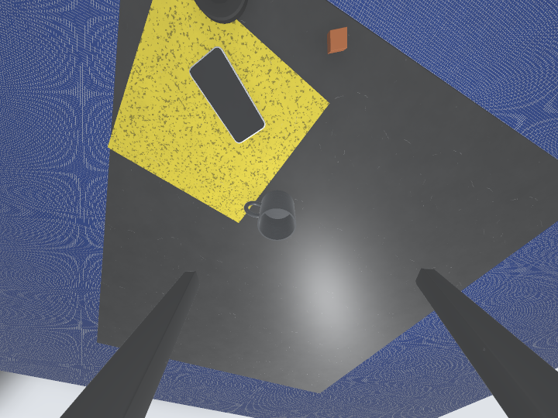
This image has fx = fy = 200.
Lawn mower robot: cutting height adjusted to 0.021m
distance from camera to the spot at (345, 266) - 0.617m
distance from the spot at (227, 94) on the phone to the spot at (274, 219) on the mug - 0.294m
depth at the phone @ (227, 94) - 0.388m
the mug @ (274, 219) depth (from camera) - 0.526m
